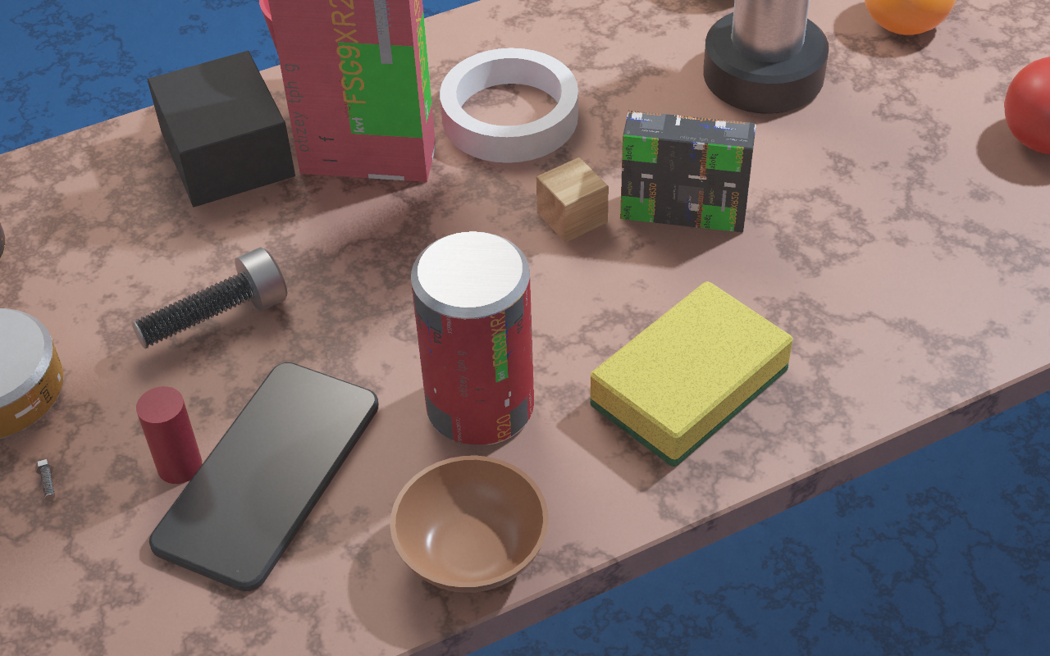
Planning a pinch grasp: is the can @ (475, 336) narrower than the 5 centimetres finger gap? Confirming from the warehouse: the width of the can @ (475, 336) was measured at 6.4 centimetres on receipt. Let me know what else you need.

no

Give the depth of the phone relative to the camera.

88.8 centimetres

